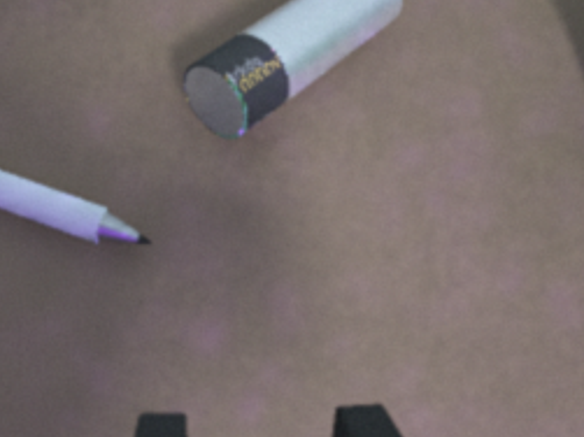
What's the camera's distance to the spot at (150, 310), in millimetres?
About 156 millimeters from the camera.
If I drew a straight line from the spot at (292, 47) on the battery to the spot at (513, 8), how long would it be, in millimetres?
~105 millimeters
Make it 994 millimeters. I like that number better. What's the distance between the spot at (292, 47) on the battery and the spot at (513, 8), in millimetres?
Looks like 105 millimeters.
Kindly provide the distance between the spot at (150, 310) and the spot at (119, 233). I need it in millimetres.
Estimated: 18 millimeters.
